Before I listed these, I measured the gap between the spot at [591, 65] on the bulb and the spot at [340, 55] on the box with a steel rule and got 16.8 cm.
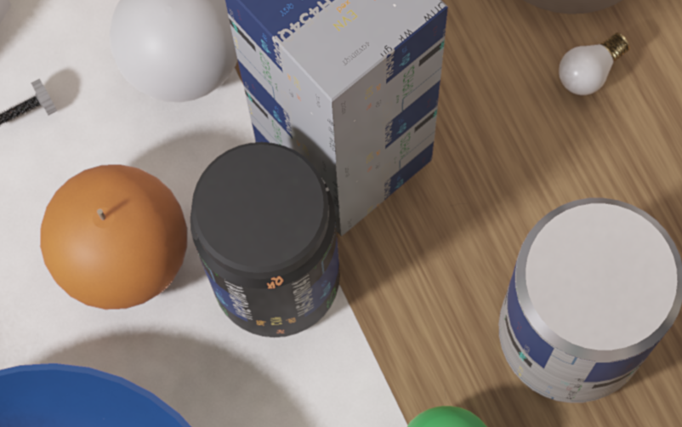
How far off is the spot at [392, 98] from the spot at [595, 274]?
about 9 cm
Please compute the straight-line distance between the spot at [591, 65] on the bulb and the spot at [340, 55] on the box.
16.8 cm
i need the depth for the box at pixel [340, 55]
about 49.3 cm
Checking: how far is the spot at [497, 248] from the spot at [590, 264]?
about 9.2 cm
